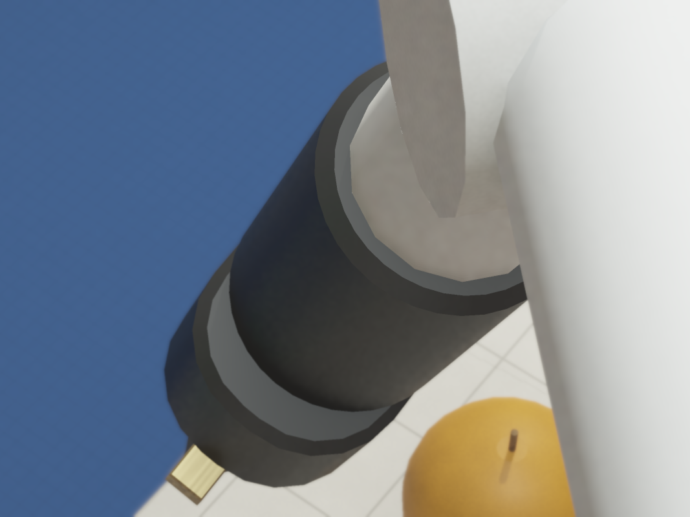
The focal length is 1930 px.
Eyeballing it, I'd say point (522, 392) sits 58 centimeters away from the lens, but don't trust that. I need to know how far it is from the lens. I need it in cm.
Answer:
About 72.1 cm from the camera.
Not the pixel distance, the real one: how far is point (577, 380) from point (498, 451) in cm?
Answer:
Estimated: 40.6 cm.
